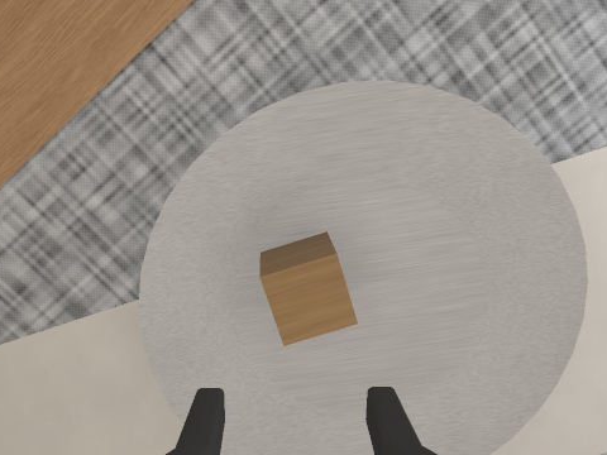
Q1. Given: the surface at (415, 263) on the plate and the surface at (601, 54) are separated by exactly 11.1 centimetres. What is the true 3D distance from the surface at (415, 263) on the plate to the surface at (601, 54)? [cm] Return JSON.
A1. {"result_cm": 11.1}

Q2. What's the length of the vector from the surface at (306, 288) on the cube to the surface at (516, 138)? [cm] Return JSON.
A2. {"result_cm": 10}

